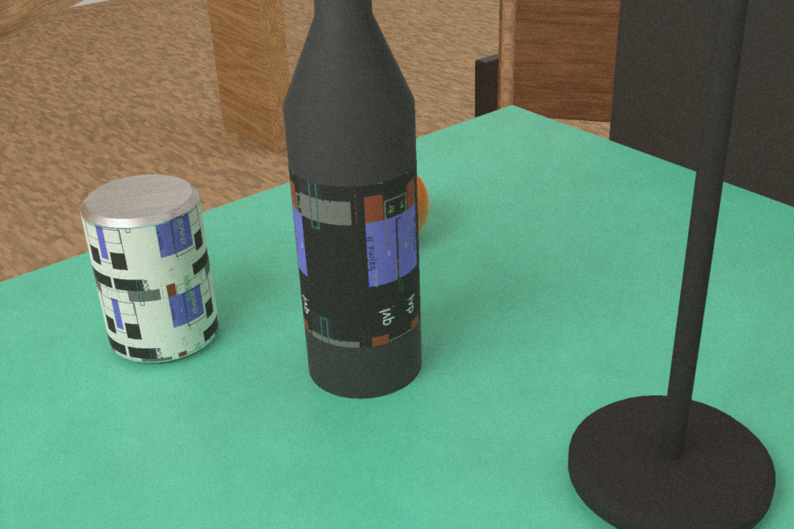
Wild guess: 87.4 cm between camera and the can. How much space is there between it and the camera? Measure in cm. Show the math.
Real size ≈ 7.2 cm
Edge pixels: (95, 281), (208, 256)
Size in pixels = √((208 − 95)² + (281 − 256)²) = 116 px
Focal length ≈ 960 px
Depth = focal length × real size ÷ size in pixels = 960 × 7.2 ÷ 116 = 59.6 cm
